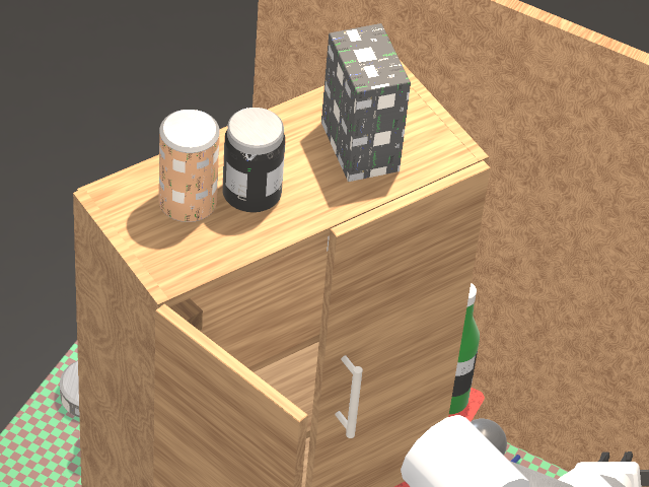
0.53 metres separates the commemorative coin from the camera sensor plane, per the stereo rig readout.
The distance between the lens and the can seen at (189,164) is 2.56 metres.
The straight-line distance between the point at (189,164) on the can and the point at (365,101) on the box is 0.21 metres.
